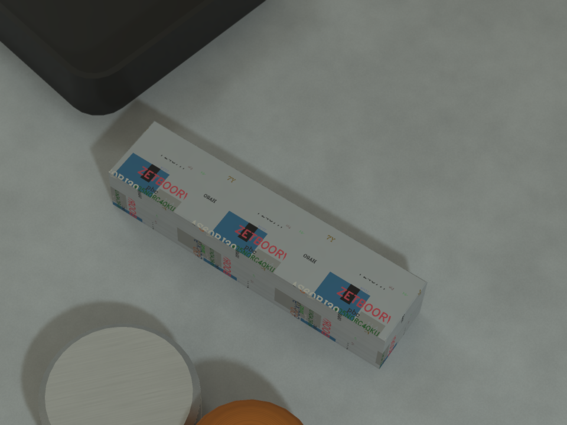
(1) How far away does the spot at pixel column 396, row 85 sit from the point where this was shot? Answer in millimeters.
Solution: 867 millimetres.
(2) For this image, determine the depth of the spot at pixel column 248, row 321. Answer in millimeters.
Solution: 777 millimetres.
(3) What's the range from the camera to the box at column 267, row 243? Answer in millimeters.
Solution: 761 millimetres.
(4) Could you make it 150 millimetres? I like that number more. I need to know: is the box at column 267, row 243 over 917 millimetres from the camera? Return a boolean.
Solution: False
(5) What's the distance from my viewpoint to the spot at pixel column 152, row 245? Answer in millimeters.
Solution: 801 millimetres.
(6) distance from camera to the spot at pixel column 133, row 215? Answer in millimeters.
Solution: 808 millimetres.
